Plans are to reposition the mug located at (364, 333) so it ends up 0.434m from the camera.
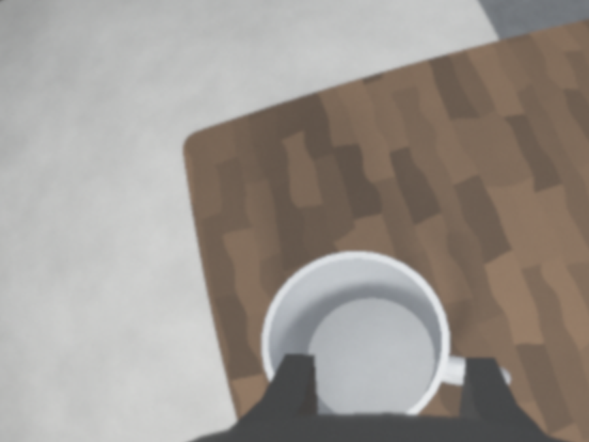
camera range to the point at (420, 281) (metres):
0.237
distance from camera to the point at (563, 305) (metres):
0.308
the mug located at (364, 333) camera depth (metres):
0.328
